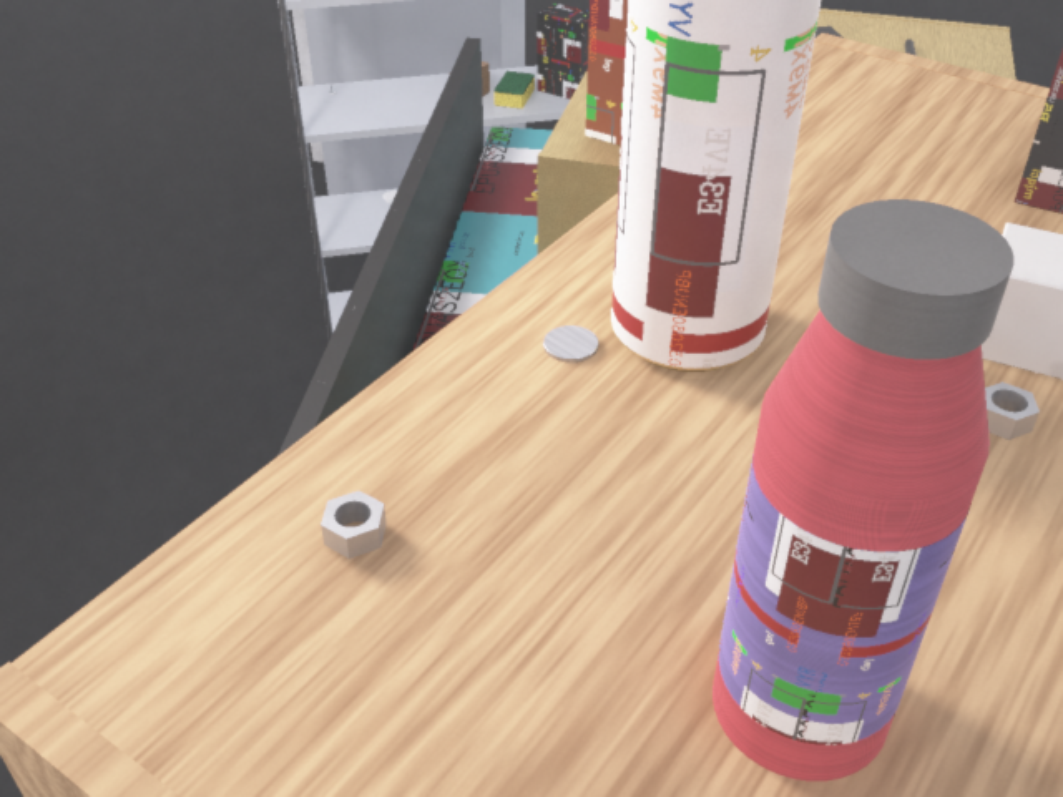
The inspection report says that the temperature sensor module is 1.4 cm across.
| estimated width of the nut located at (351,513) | 1.8 cm |
